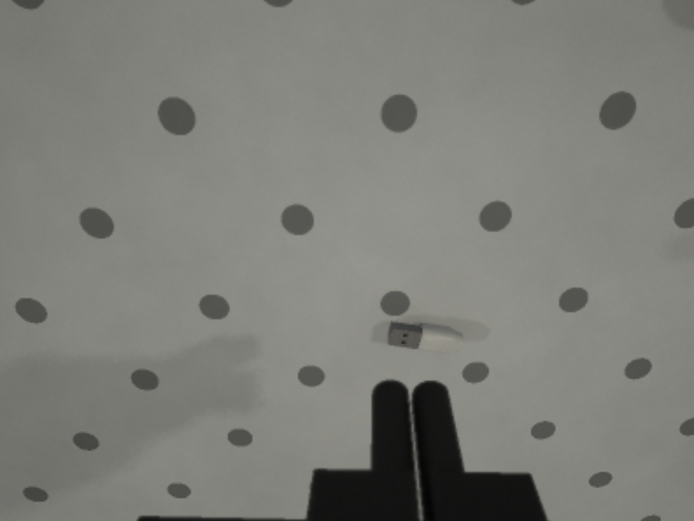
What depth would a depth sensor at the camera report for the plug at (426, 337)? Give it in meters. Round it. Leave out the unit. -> 0.18
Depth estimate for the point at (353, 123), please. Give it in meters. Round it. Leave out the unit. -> 0.16
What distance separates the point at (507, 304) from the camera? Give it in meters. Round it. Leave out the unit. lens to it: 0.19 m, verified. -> 0.19
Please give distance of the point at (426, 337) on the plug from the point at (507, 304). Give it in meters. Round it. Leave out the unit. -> 0.04
